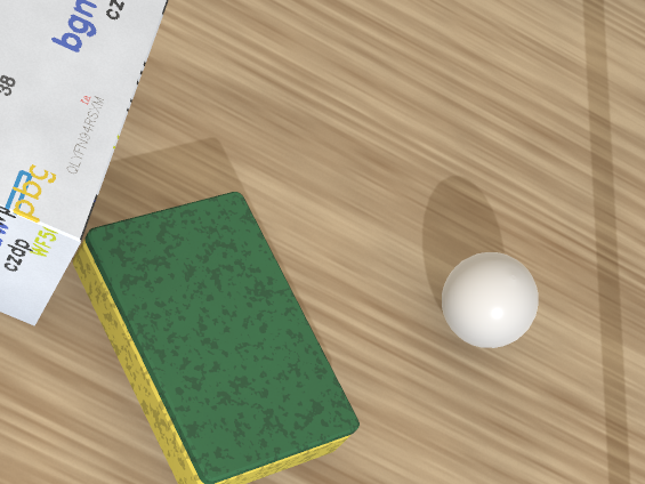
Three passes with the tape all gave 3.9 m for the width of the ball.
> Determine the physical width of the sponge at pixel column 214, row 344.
~7.4 cm
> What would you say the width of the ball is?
That 3.9 m doesn't fit this picture. I'd estimate 3.9 cm.
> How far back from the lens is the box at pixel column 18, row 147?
~57.4 cm
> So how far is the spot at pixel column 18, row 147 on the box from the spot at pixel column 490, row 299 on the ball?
~20.5 cm
